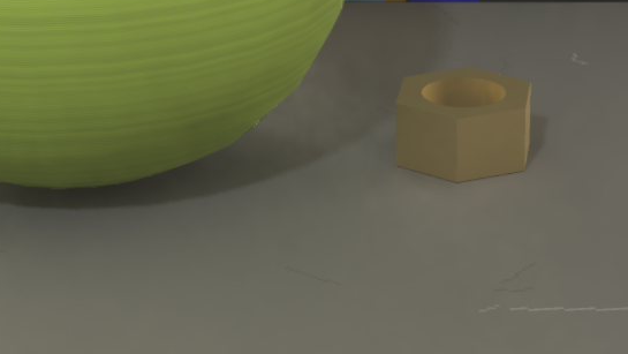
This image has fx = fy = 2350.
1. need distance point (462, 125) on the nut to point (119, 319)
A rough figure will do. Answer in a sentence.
The distance is about 6 cm.
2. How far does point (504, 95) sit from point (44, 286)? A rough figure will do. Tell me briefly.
Looks like 8 cm.
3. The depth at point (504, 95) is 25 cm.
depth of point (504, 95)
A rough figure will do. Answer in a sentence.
It's 25 cm away.
